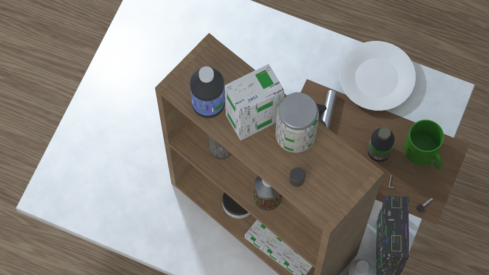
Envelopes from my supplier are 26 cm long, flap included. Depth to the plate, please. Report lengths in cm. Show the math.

Physical size ≈ 20.4 cm
Edge pixels: (339, 75), (415, 75)
Size in pixels = 415 − 339 = 76 px
Focal length ≈ 1190 px
Distance from the camera = focal length × physical size ÷ size in pixels = 1190 × 20.4 ÷ 76 = 319.4 cm
